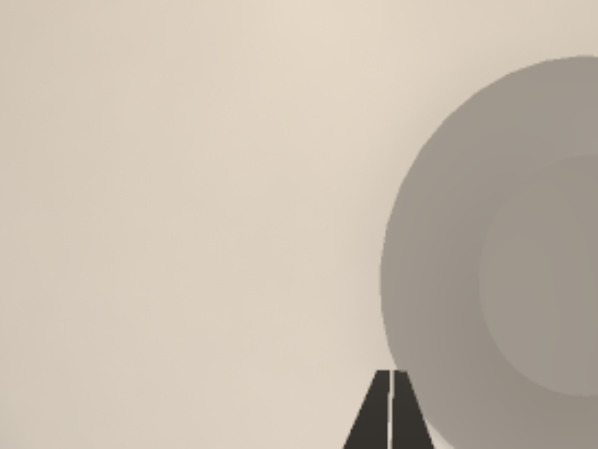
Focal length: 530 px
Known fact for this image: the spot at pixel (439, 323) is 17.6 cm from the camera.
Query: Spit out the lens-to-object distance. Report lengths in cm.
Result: 17.6
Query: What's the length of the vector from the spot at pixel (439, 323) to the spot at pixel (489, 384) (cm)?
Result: 3
